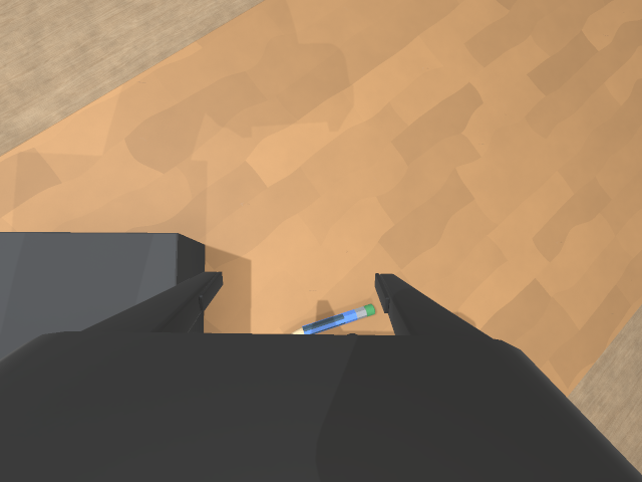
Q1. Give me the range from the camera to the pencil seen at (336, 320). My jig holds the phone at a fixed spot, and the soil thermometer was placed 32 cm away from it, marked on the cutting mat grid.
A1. 29 cm

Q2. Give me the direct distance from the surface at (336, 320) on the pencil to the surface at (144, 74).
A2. 29.6 cm

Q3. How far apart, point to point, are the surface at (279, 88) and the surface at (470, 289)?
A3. 29.5 cm

